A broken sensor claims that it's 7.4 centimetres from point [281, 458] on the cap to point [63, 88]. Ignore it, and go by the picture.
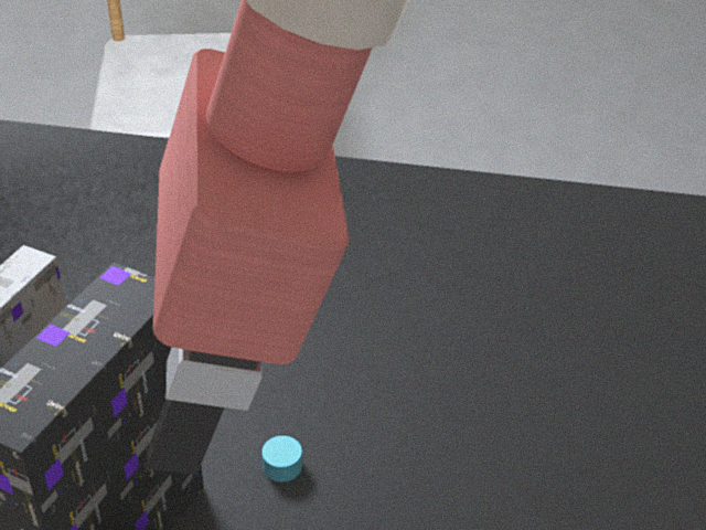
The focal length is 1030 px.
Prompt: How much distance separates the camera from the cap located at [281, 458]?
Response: 84.1 centimetres.

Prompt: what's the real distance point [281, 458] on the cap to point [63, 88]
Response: 244 centimetres.

